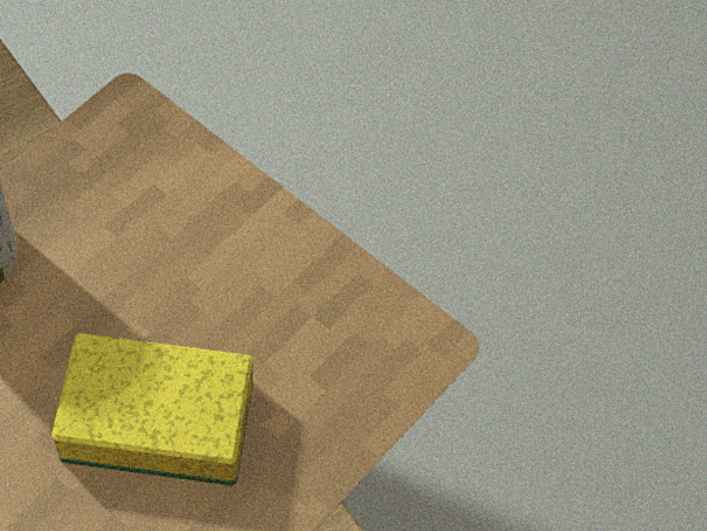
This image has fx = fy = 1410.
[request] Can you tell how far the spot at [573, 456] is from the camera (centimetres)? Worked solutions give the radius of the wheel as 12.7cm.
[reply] 158.8
